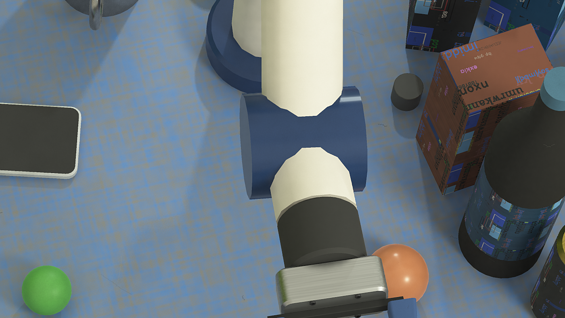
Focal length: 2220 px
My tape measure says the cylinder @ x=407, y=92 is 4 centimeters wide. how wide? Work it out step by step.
True size = 4.0 cm (as stated)
No estimate is needed, so the answer is 4.0 cm.
